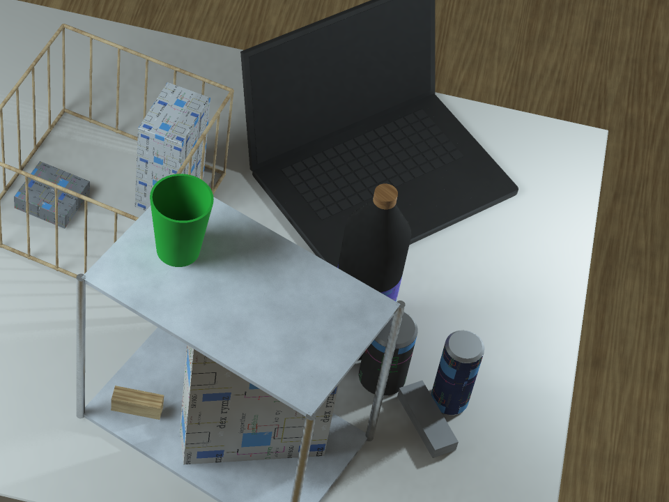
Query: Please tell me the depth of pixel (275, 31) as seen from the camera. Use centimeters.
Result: 419
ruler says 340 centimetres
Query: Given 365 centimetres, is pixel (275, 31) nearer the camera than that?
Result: yes
